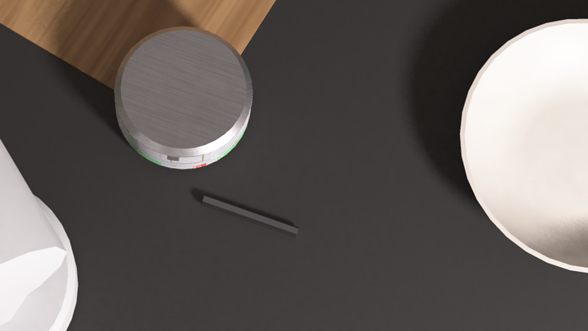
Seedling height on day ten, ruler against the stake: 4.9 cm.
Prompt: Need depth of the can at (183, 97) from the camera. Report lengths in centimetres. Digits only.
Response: 90.7

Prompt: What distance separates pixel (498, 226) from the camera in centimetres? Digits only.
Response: 90.7

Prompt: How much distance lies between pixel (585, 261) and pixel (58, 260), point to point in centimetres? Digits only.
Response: 34.7

